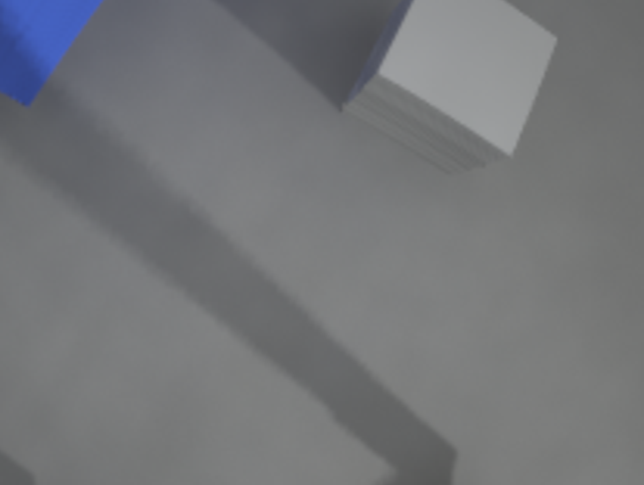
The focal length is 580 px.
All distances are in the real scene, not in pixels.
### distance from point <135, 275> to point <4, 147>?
40 mm

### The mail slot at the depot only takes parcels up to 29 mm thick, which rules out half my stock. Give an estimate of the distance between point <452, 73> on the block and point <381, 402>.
70 mm

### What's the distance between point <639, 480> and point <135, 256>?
145 mm

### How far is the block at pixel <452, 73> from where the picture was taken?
99 mm

